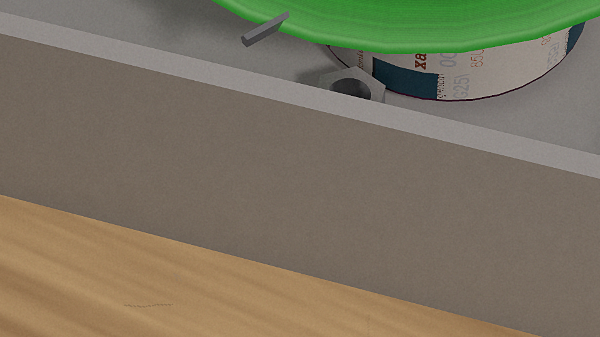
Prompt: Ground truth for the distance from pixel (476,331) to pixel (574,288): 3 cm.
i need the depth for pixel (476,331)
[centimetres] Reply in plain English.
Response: Pixel (476,331) is at a depth of 40 cm.

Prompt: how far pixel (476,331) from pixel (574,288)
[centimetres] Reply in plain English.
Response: Between pixel (476,331) and pixel (574,288), the distance is 3 cm.

